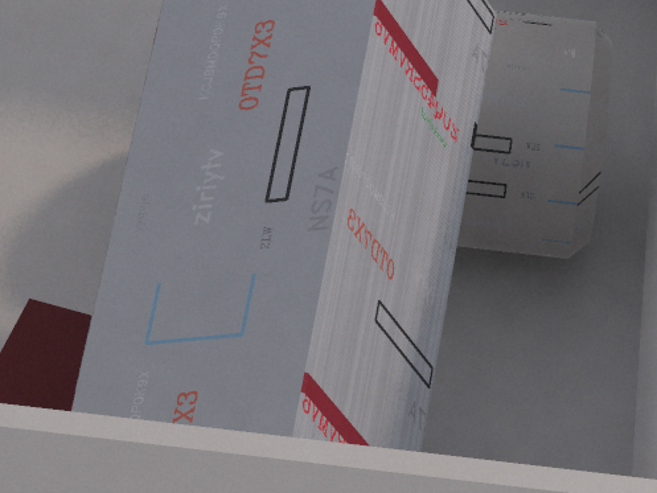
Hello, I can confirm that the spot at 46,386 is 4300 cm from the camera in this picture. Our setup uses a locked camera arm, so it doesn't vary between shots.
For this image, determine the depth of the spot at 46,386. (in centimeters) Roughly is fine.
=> Roughly 113 cm. The 4300 cm figure must have the wrong number or unit.
